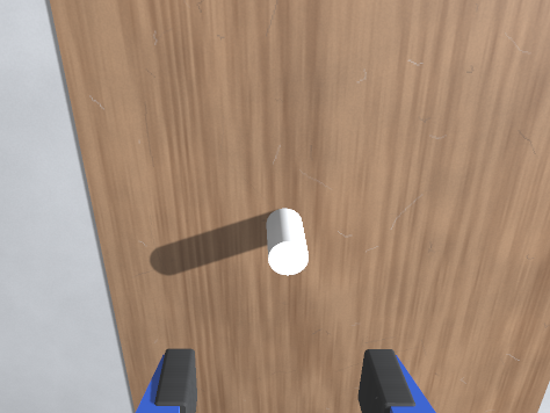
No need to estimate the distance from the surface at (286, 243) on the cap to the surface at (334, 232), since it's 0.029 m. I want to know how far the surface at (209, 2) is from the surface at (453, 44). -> The straight-line distance between the surface at (209, 2) and the surface at (453, 44) is 0.067 m.
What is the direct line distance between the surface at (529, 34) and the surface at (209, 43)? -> Straight-line distance, the surface at (529, 34) to the surface at (209, 43): 0.087 m.
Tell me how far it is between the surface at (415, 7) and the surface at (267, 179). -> The 3D distance between the surface at (415, 7) and the surface at (267, 179) comes to 0.063 m.
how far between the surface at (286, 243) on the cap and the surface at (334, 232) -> Measured in 3D, the distance from the surface at (286, 243) on the cap to the surface at (334, 232) is 0.029 m.
